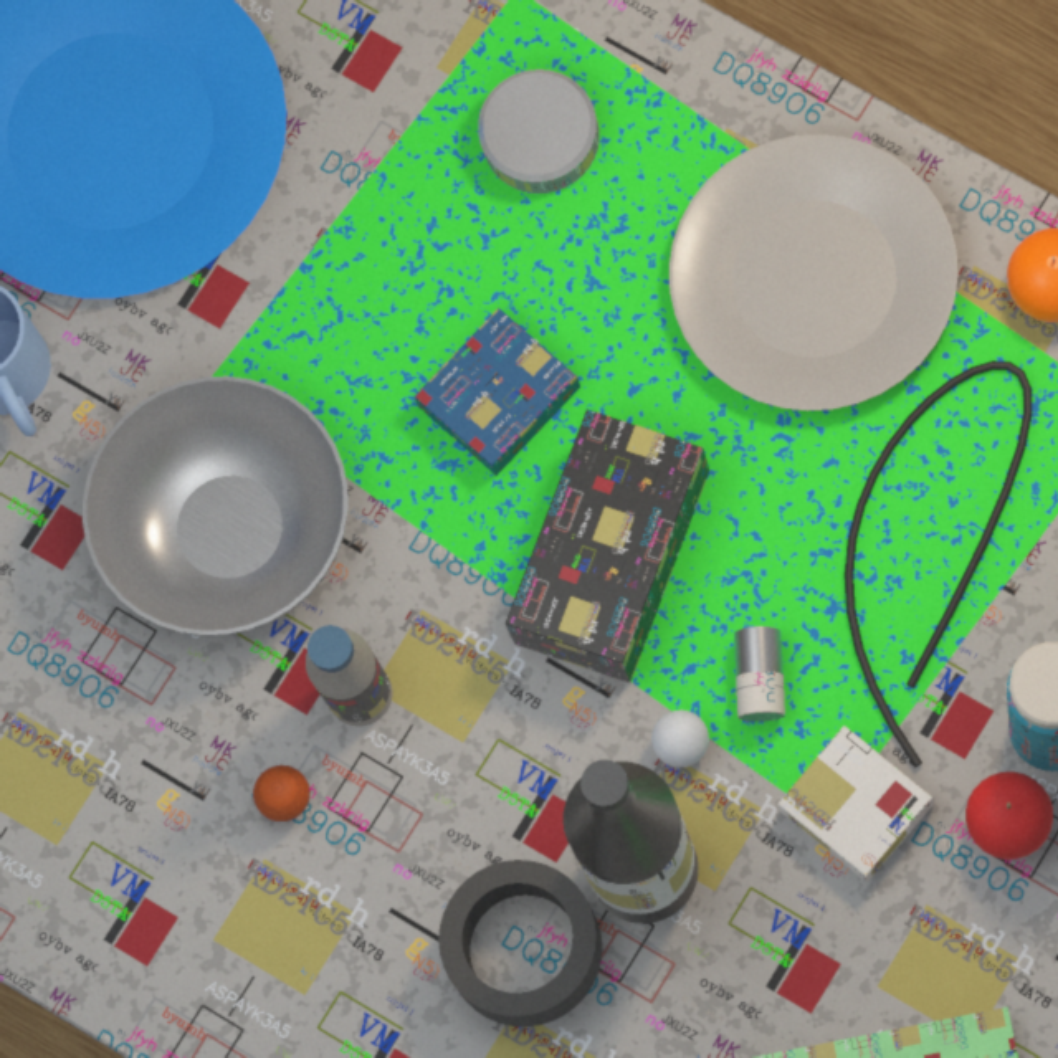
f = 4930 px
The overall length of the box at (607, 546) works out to 0.17 m.
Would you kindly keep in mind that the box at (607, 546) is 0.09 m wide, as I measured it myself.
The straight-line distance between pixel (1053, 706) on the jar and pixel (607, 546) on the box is 0.33 m.
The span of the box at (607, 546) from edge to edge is 0.09 m.
